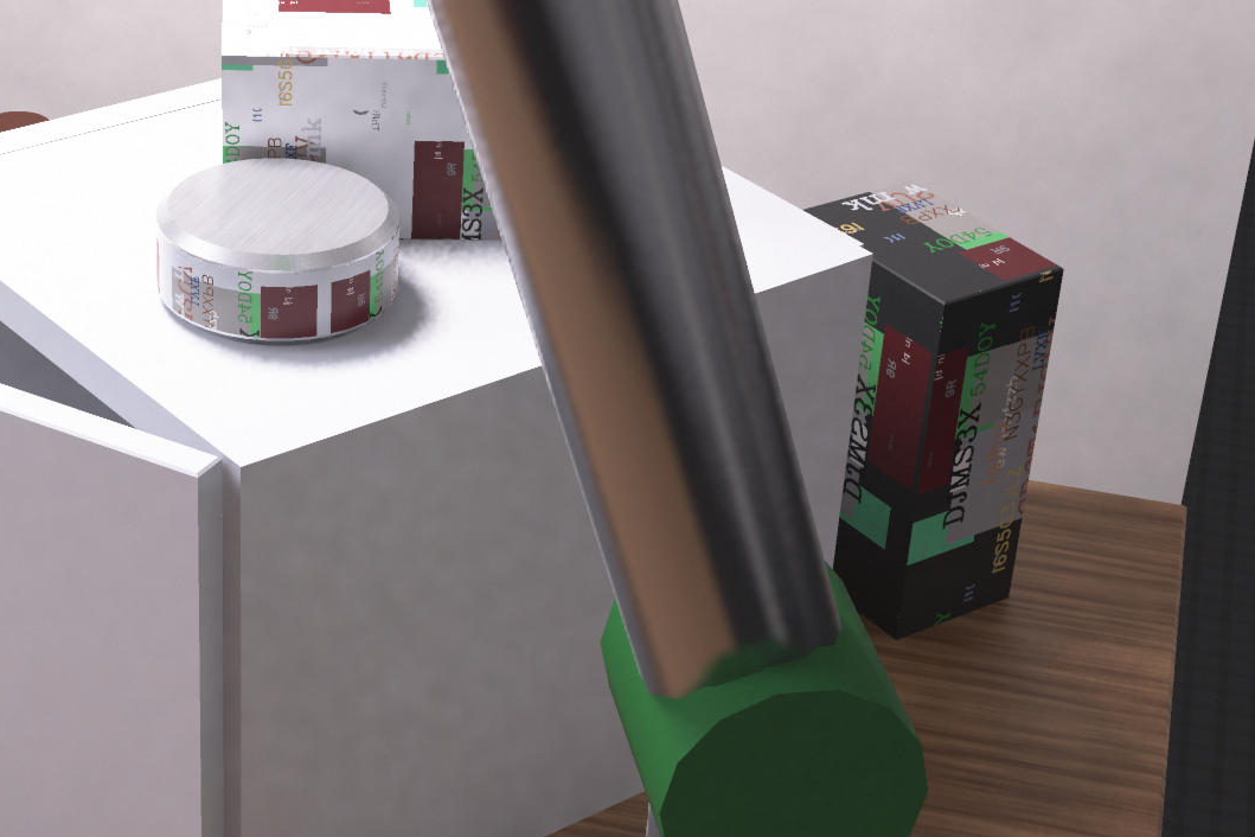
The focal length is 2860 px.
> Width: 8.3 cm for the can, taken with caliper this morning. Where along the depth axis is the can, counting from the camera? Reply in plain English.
Depth: 96.8 cm.
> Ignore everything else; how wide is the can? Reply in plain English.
8.3 cm wide.
